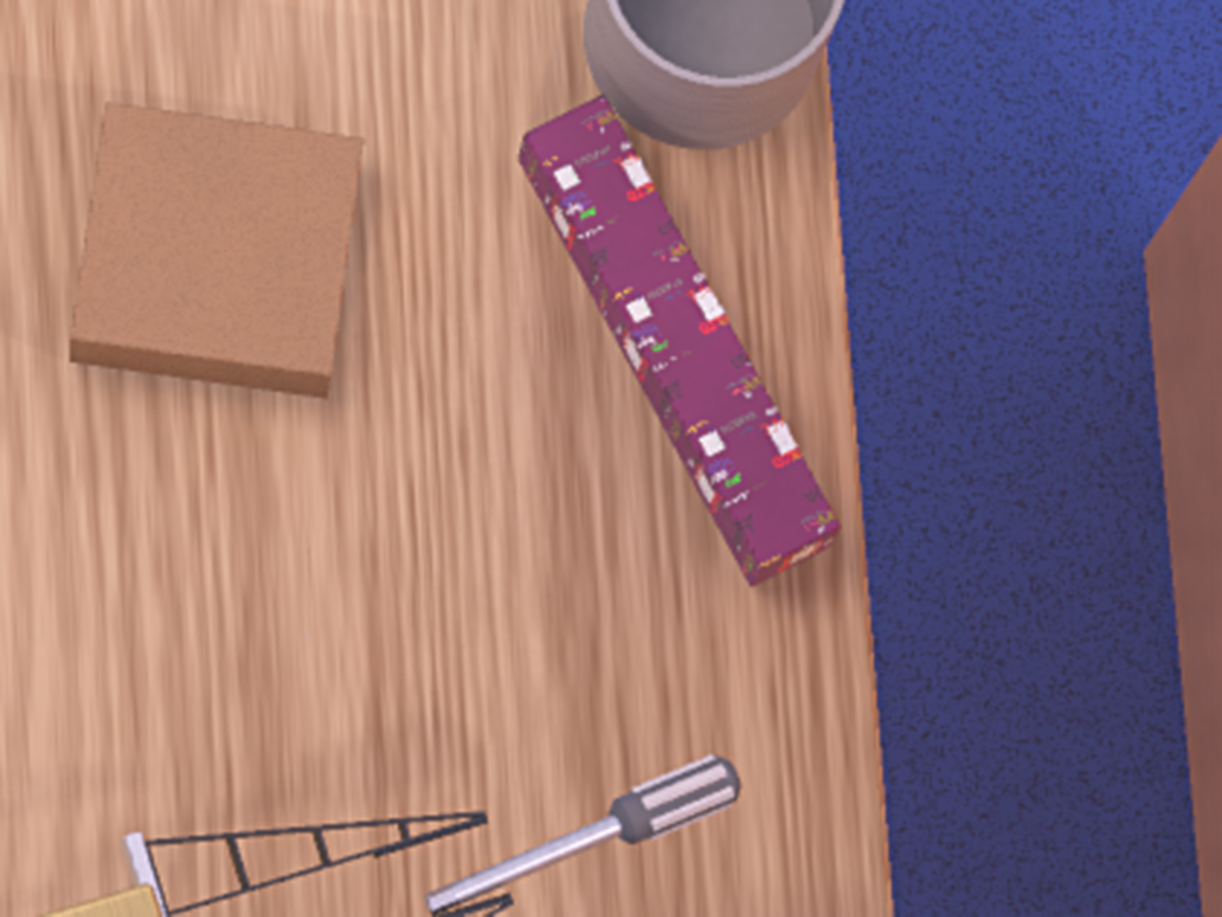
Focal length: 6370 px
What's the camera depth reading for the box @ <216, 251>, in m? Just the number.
2.39
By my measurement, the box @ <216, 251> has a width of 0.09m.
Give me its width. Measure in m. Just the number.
0.09
